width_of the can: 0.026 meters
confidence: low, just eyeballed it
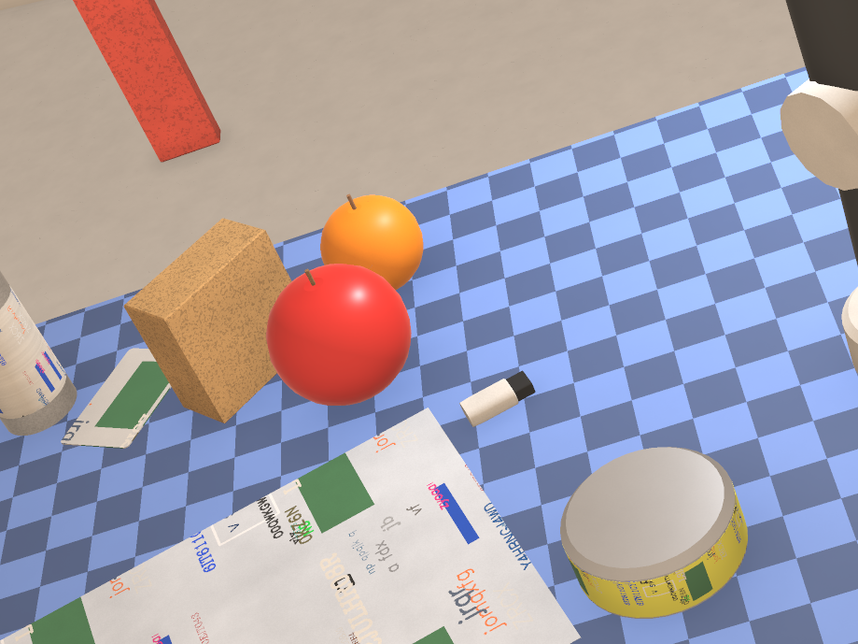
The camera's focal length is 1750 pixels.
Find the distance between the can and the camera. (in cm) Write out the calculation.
True size ≈ 8.2 cm
Opposite edges: (572, 566), (737, 499)
Size in pixels = √((737 − 572)² + (566 − 499)²) = 178 px
Distance = focal length × true size ÷ size in pixels = 1750 × 8.2 ÷ 178 = 80.6 cm
